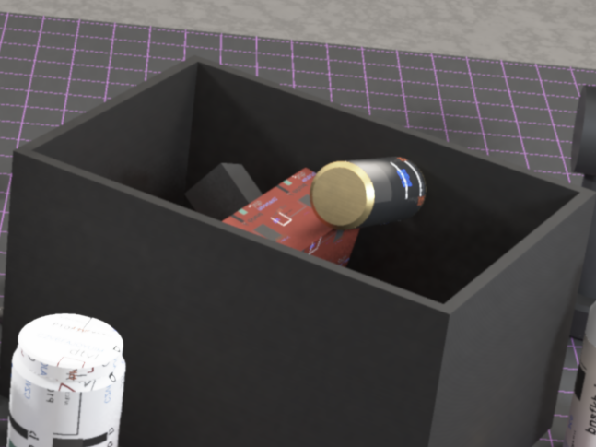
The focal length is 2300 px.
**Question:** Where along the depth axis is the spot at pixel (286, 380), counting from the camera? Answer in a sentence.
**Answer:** The depth of the spot at pixel (286, 380) is 1.71 metres.

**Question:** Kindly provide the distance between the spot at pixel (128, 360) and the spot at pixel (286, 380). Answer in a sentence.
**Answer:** Measured point to point, the spot at pixel (128, 360) and the spot at pixel (286, 380) are 0.14 metres apart.

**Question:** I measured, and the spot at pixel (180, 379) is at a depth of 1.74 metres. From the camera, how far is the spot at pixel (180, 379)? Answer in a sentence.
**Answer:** The z-distance from the camera to the spot at pixel (180, 379) is 1.74 metres.

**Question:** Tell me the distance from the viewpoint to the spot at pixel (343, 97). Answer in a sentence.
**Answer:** Relative to the camera, the spot at pixel (343, 97) sits at a depth of 2.45 metres.

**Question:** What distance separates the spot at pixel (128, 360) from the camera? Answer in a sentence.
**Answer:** The distance from the camera to the spot at pixel (128, 360) is 1.76 metres.

